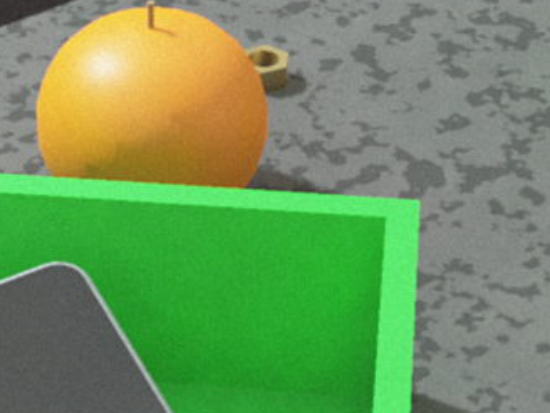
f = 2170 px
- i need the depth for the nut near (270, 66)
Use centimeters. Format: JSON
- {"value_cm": 88.2}
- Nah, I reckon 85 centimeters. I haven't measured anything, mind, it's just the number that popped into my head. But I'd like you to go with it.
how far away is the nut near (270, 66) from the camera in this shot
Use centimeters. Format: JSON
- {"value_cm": 88.2}
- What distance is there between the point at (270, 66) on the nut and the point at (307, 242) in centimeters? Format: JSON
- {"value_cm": 21.4}
